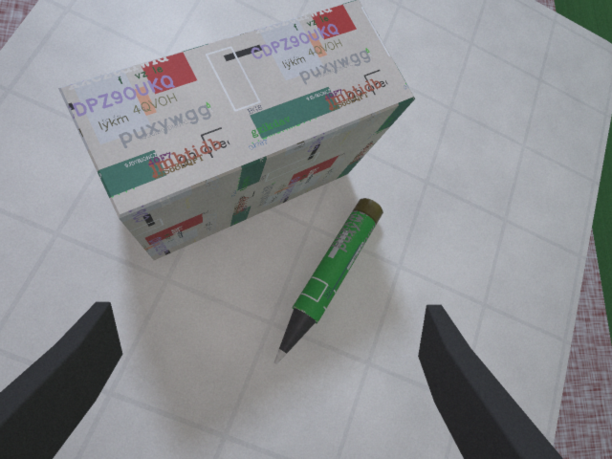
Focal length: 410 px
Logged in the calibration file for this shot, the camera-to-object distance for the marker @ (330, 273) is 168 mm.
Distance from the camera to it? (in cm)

16.8 cm.

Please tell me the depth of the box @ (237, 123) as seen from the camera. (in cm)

11.4 cm.

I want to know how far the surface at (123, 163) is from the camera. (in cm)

10.4 cm.

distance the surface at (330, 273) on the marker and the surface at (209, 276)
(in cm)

4.9 cm.

